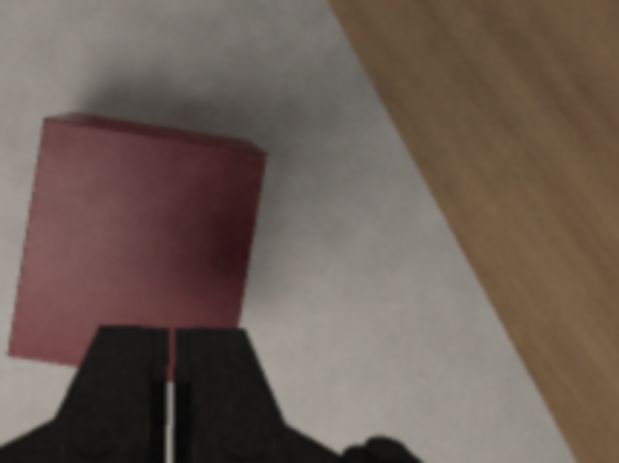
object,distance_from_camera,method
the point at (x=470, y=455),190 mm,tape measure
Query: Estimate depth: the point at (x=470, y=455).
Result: 190 mm
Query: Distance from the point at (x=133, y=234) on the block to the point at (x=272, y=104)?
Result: 54 mm
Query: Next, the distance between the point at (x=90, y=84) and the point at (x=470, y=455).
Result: 135 mm
